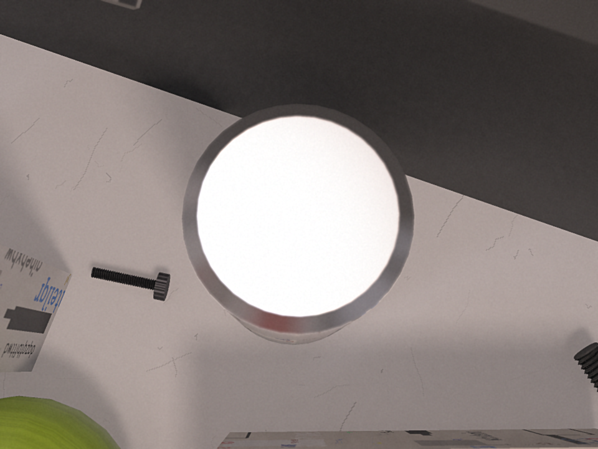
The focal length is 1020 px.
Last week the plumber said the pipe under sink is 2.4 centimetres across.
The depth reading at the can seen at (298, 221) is 23 centimetres.
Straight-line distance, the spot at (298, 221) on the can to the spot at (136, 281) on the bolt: 14 centimetres.
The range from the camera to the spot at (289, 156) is 23 centimetres.
